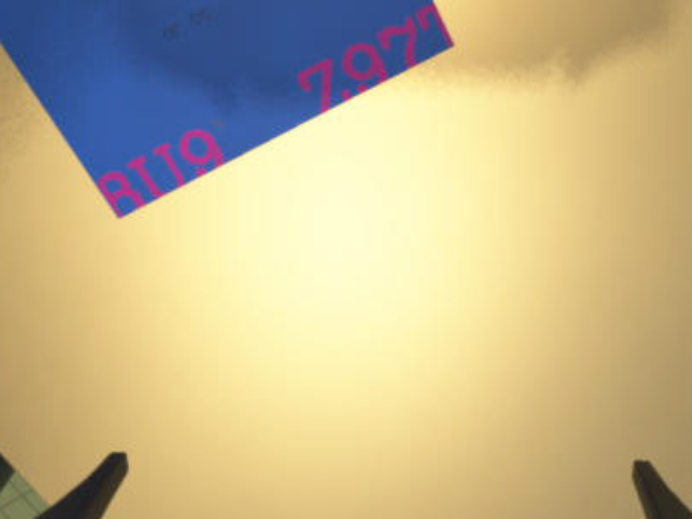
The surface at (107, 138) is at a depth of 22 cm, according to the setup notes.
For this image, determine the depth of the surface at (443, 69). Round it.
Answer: 22 cm
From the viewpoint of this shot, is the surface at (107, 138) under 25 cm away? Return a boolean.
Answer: True
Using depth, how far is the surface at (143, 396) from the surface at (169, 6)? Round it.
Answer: 11 cm
